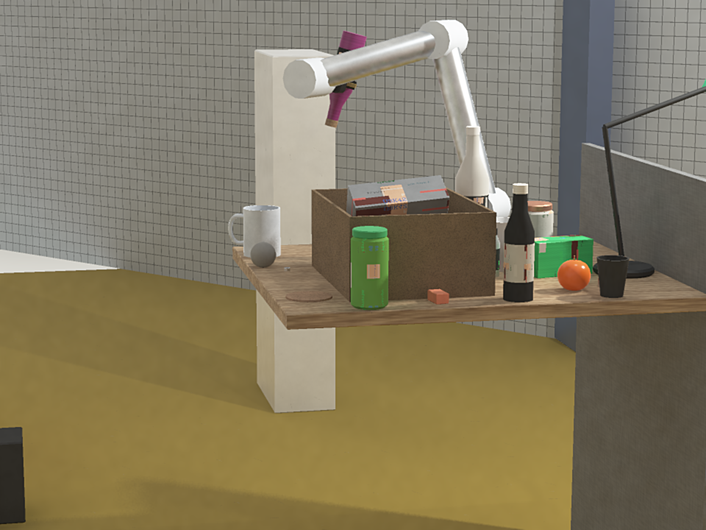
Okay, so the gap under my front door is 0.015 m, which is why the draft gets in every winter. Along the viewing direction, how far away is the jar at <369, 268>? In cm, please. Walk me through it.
Actual size ≈ 16.0 cm
Endpoints: (369, 226), (369, 309)
Size in pixels = 309 - 226 = 83 px
Focal length ≈ 1600 px
Distance from the camera = focal length × actual size / size in pixels = 1600 × 16.0 / 83 = 308.4 cm
